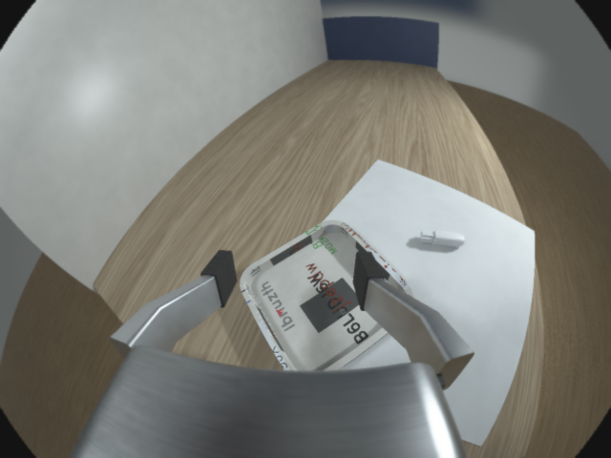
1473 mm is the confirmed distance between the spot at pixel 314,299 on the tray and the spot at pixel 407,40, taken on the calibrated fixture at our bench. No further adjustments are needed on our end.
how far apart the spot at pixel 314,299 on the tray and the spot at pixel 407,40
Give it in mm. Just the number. 1473
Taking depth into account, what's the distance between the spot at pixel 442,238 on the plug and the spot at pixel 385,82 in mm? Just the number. 742
